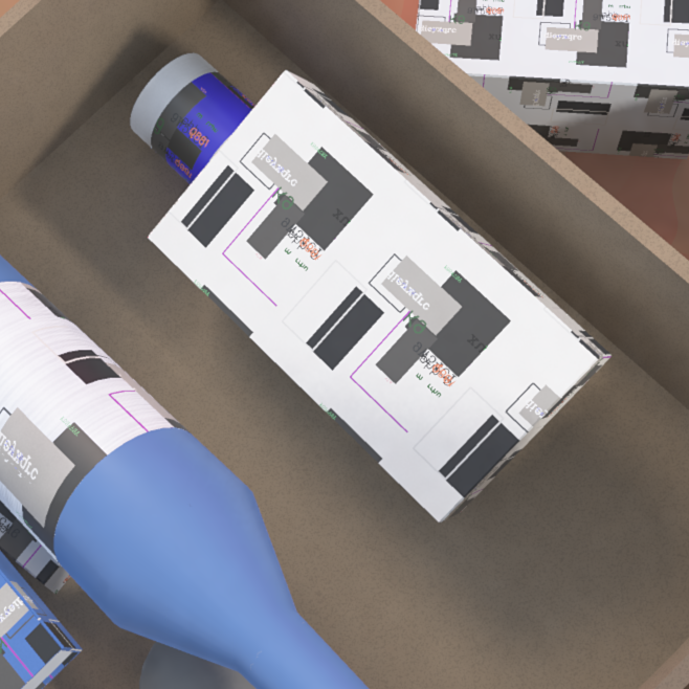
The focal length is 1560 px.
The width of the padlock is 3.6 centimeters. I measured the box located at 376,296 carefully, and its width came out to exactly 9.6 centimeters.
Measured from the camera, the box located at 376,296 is 64.9 centimeters away.
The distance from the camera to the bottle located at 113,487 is 58.6 centimeters.
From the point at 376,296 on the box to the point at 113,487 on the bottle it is 14.5 centimeters.
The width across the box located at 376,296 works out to 9.6 centimeters.
